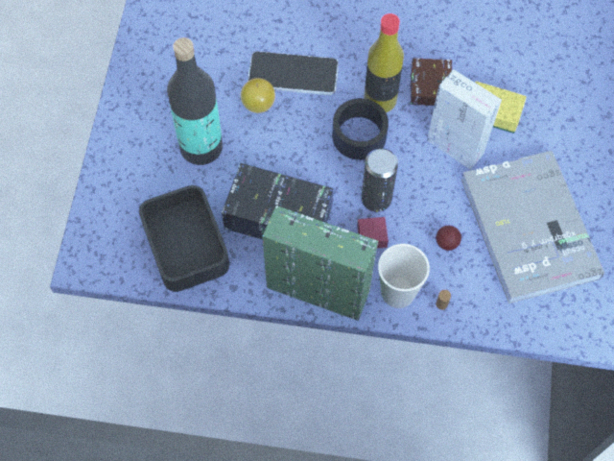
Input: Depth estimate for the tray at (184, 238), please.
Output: Around 1.73 m
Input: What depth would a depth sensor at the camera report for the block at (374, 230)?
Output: Around 1.71 m
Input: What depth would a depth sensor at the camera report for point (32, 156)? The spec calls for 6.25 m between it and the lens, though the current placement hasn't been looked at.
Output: Around 2.87 m
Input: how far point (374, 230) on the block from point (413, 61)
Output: Around 0.34 m
